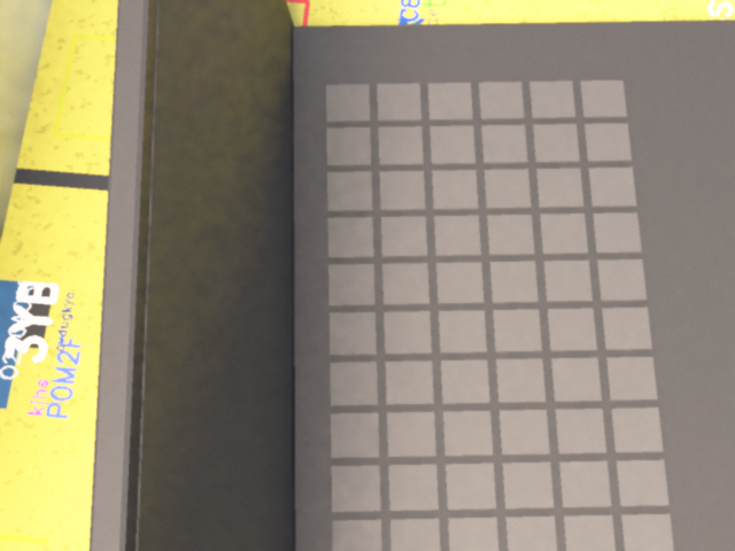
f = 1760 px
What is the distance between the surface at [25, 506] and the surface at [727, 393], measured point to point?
241mm
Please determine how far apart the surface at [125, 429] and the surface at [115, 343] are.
21mm
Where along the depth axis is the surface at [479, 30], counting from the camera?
669mm
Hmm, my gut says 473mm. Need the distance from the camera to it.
669mm
